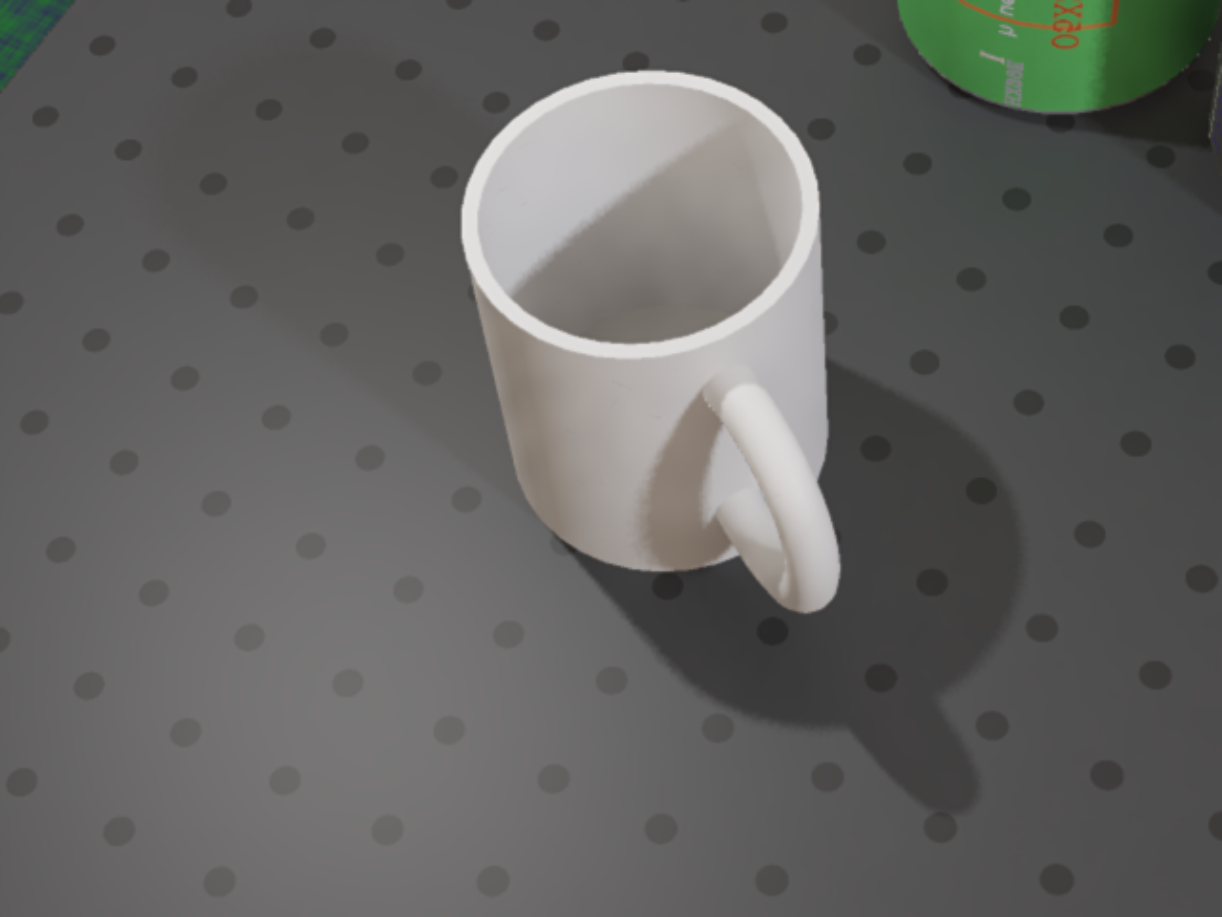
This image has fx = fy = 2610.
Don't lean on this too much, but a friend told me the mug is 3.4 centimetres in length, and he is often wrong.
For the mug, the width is 6.5 centimetres.
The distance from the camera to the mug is 55 centimetres.
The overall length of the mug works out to 10.1 centimetres.
